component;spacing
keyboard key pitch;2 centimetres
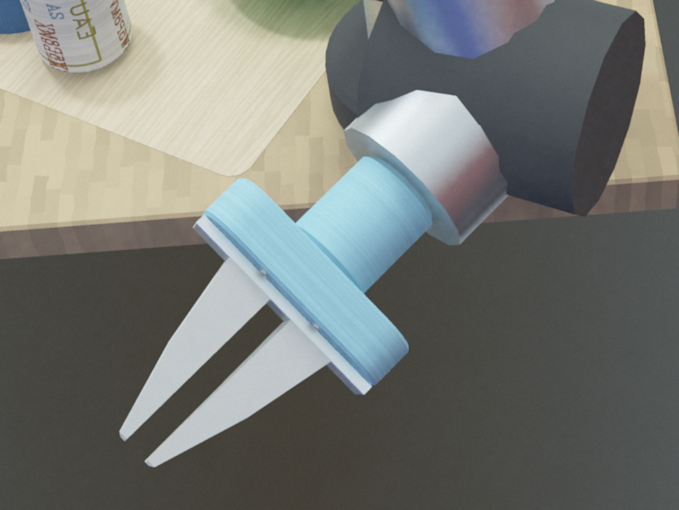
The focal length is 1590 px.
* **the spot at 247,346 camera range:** 168.9 centimetres
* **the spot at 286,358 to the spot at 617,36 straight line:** 20.7 centimetres
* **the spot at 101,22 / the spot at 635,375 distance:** 83 centimetres
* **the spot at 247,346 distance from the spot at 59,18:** 77.7 centimetres
